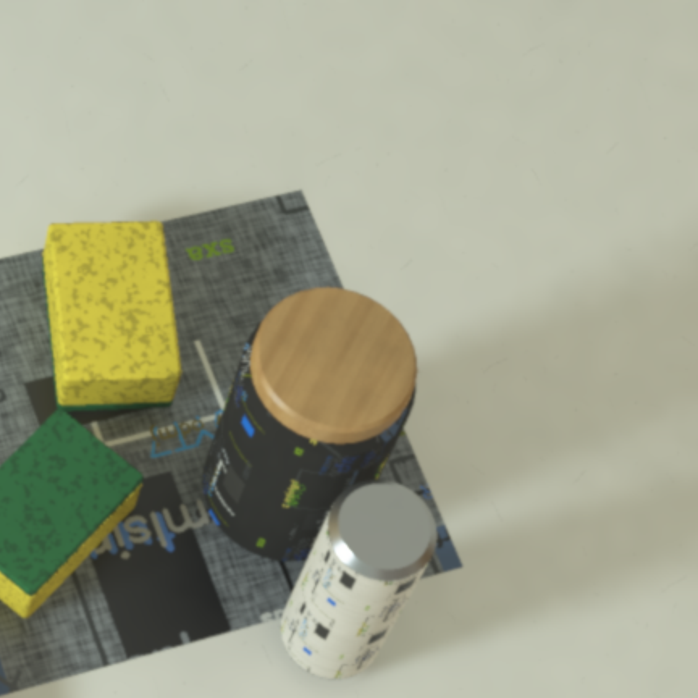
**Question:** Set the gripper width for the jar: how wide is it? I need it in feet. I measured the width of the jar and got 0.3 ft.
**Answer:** 0.3 ft

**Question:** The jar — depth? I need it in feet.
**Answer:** 4.4 ft

